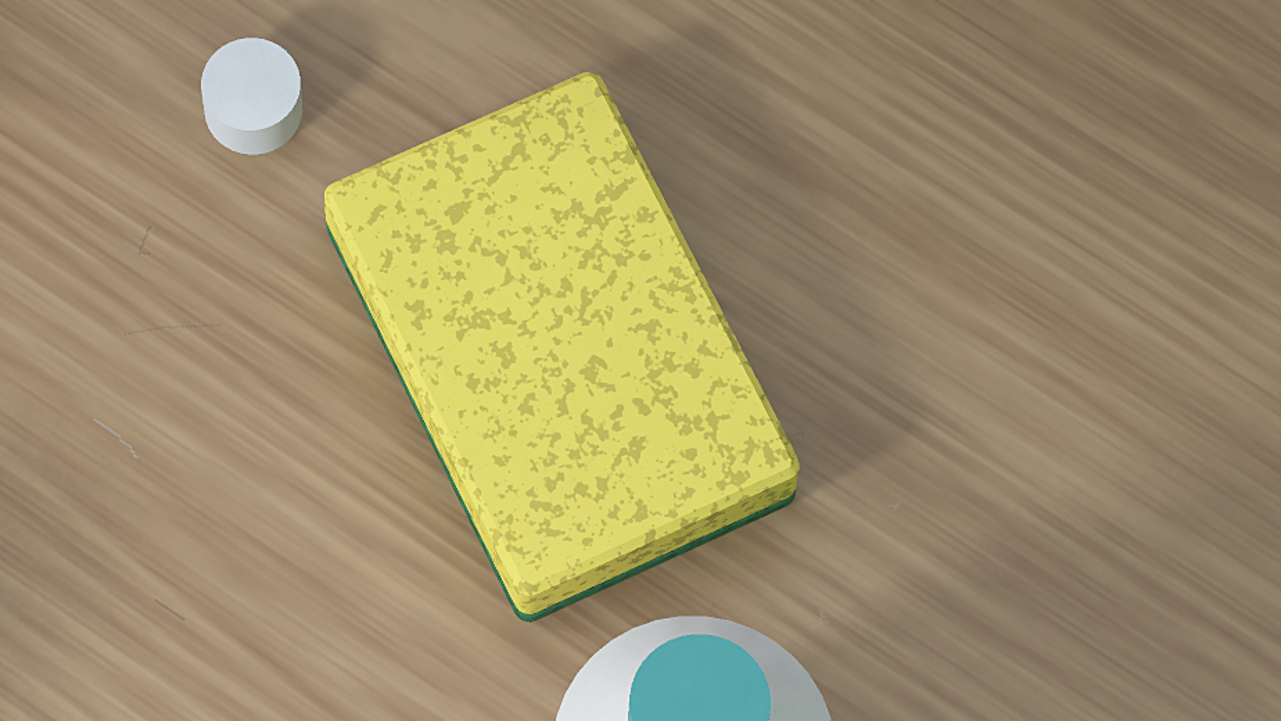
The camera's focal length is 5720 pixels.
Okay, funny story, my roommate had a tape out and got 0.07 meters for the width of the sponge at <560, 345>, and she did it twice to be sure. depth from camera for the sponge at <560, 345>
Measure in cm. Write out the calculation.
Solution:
Physical span ≈ 7.0 cm (as stated)
Edge pixels: (418, 414), (701, 274)
Apparent span = √((701 − 418)² + (414 − 274)²) = 316 px
Distance from the camera = focal length × physical span ÷ apparent span = 5720 × 7.0 ÷ 316 = 126.7 cm
